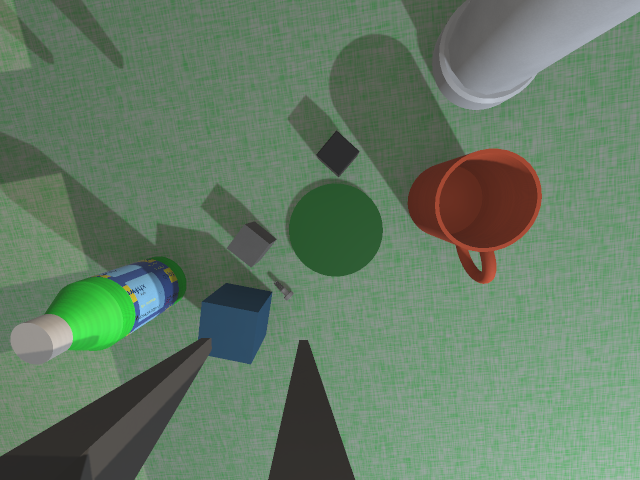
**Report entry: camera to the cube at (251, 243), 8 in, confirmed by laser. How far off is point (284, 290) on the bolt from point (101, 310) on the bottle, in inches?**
A string stretched from point (101, 310) on the bottle to point (284, 290) on the bolt would measure 5 in.

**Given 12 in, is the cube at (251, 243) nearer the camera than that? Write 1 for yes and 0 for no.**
1

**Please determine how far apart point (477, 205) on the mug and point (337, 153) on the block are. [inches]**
The 3D distance between point (477, 205) on the mug and point (337, 153) on the block comes to 5 in.

